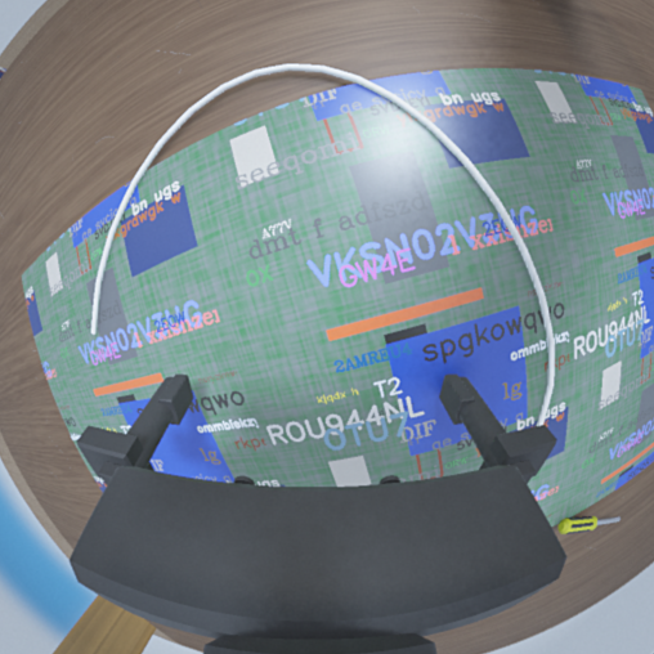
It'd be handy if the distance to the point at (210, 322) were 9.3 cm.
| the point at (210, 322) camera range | 12.9 cm |
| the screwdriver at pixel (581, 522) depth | 12.3 cm |
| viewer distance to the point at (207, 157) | 11.4 cm |
